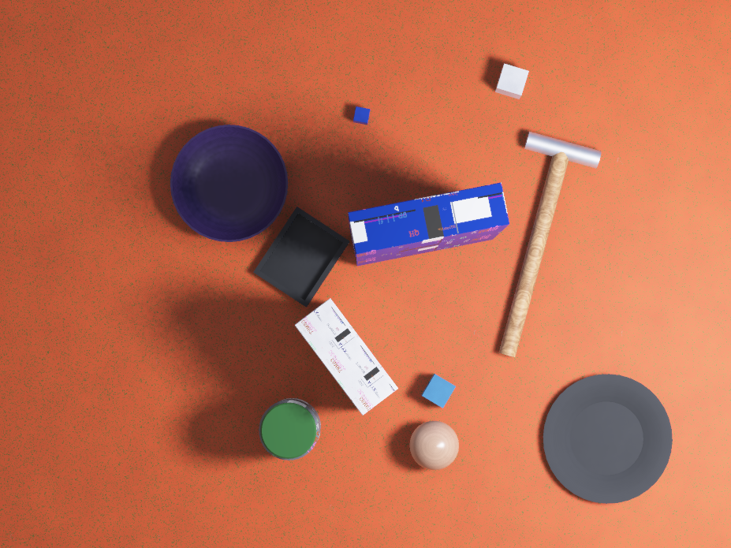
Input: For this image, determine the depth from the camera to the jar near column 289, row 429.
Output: ~2.35 m
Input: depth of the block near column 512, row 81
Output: ~2.47 m
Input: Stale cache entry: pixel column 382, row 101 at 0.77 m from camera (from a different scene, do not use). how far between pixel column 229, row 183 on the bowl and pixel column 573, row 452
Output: ~0.64 m
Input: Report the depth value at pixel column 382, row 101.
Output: ~2.5 m
